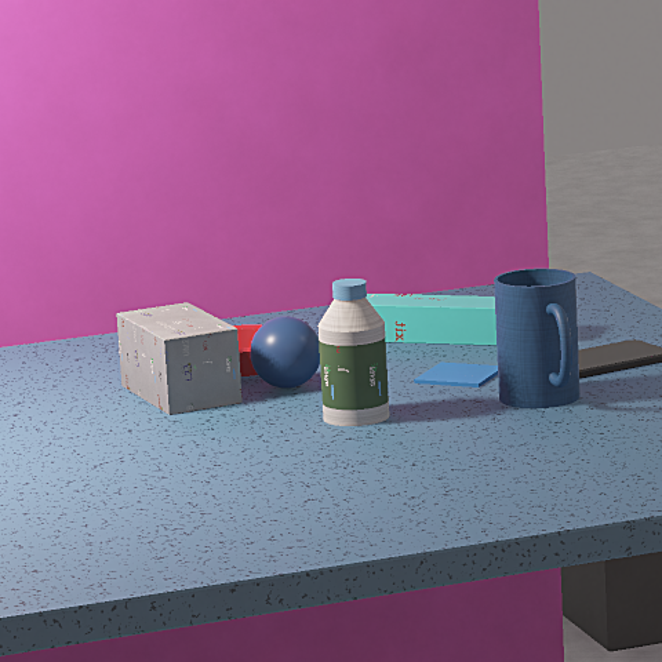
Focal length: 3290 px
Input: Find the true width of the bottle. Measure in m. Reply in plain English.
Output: That'd be about 0.06 meters.
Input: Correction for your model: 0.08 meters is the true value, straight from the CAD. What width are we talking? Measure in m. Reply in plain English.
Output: 0.08 meters
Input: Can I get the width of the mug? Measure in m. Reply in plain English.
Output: 0.1 meters wide.
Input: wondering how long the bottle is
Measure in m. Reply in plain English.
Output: 0.18 meters end to end.
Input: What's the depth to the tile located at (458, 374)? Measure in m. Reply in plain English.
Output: 4.27 meters.
